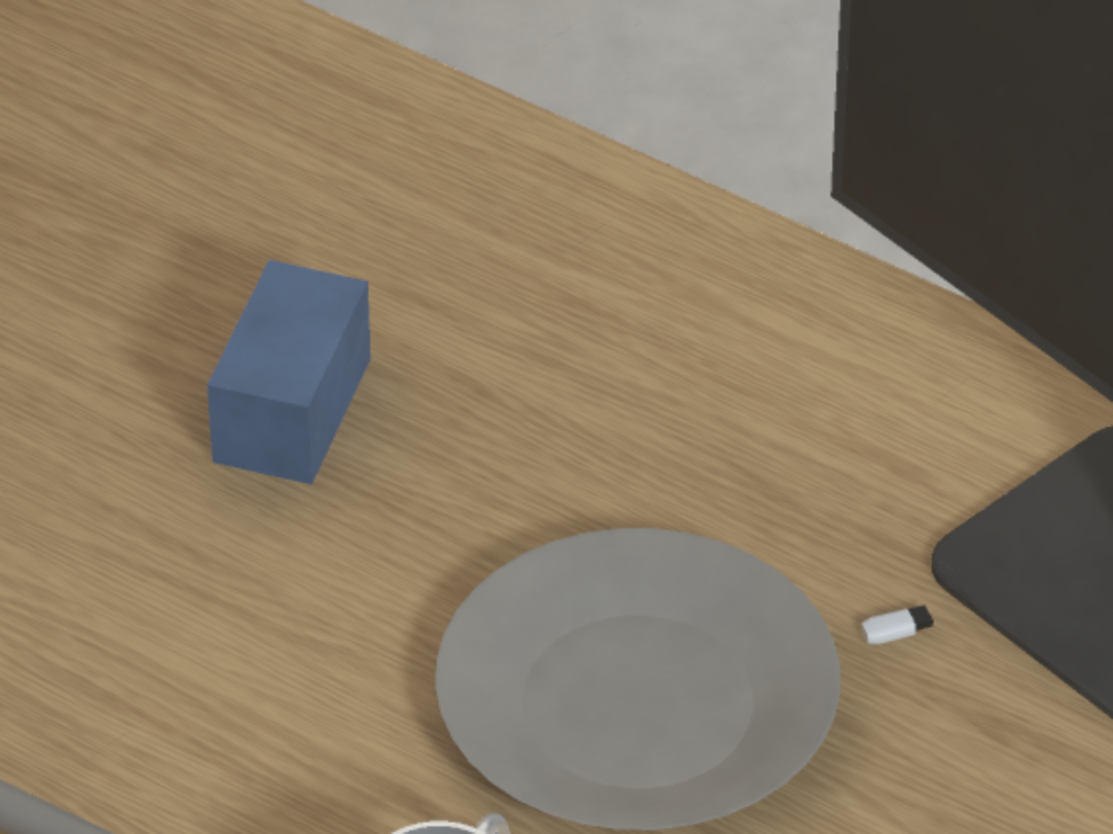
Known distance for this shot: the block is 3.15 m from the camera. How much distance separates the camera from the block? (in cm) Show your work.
Depth ~ 315.0 cm, as given
Answer: 315.0 cm
